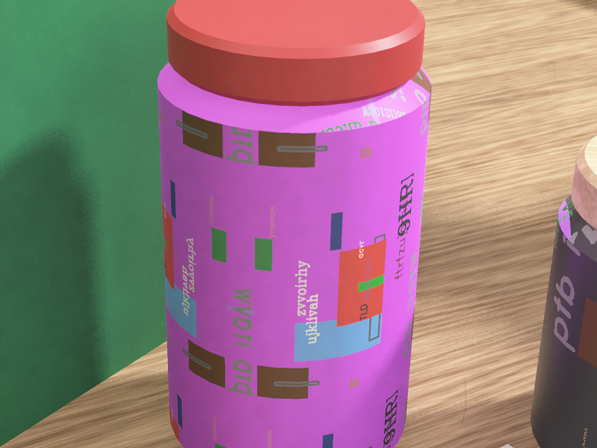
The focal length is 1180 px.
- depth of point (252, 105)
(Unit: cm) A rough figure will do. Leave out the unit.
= 29
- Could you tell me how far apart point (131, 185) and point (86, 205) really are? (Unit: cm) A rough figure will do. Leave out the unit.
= 2
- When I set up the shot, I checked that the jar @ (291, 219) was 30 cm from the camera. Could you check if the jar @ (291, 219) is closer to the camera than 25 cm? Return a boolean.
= False
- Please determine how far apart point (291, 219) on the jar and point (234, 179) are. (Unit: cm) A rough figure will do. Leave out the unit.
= 2
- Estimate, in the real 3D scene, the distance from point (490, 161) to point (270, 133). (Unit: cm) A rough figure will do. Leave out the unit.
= 29
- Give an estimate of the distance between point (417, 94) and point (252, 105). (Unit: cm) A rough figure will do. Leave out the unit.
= 5
